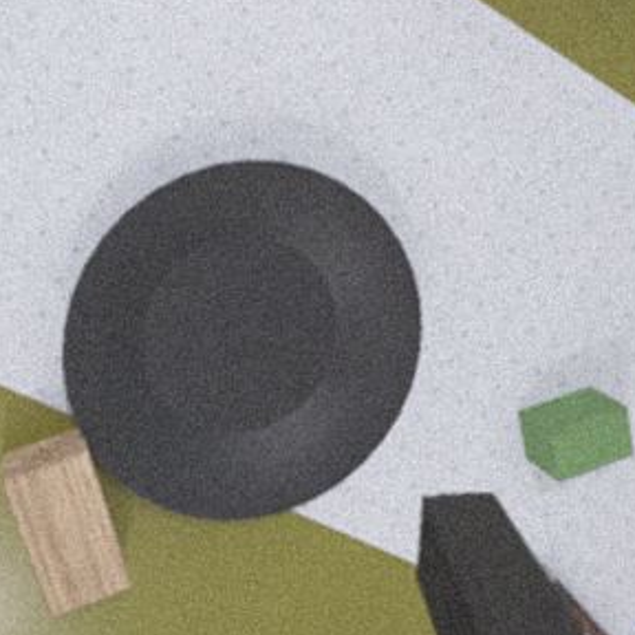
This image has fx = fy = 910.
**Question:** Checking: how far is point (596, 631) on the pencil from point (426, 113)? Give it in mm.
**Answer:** 289

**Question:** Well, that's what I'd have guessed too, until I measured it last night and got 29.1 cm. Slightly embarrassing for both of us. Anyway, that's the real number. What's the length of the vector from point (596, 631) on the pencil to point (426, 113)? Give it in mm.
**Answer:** 291

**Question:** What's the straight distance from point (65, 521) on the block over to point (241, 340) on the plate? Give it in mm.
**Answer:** 106

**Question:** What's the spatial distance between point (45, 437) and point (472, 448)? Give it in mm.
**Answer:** 209

